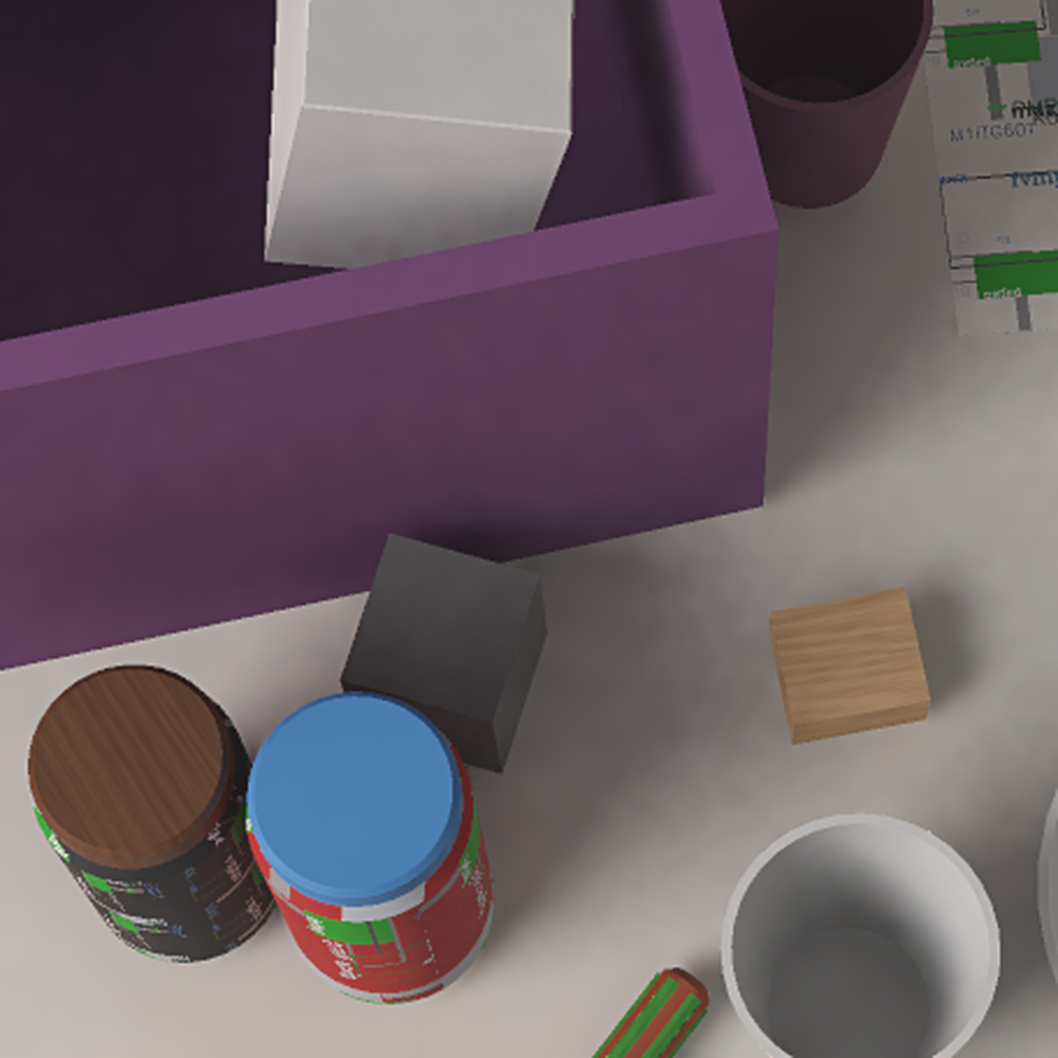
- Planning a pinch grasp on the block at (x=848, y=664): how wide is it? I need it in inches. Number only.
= 1.8
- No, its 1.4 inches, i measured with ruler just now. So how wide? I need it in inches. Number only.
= 1.4
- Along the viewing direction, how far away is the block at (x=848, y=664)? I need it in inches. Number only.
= 34.3
